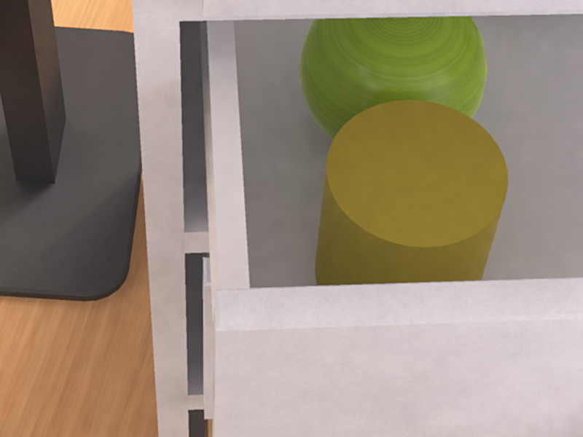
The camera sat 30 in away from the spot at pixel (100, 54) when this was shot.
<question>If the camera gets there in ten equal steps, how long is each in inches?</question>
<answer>3 in.</answer>
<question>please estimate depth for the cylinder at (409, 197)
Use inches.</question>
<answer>About 12.9 in.</answer>
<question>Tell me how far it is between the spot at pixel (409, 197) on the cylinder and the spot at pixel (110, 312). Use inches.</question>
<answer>About 14.8 in.</answer>
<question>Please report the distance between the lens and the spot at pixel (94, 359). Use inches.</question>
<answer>About 26.3 in.</answer>
